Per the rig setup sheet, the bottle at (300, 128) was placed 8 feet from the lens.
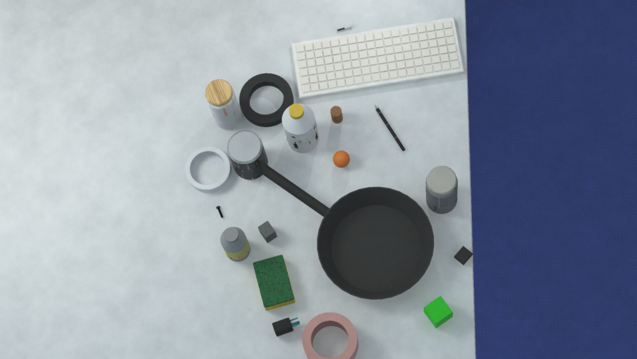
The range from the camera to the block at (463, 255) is 8 feet.
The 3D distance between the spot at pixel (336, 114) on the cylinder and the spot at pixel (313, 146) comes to 0.2 feet.
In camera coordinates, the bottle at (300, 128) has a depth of 8 feet.
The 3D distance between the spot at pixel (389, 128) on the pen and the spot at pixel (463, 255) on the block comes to 0.9 feet.
